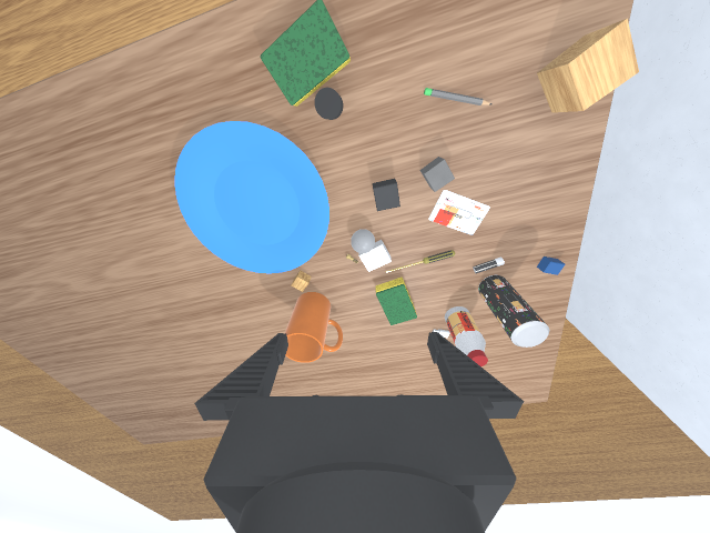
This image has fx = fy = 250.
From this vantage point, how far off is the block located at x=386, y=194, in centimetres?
Close to 36.4 cm.

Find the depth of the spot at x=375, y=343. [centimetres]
Looks like 57.3 cm.

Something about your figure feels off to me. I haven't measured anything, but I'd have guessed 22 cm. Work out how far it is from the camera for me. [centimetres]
Roughly 57.3 cm.

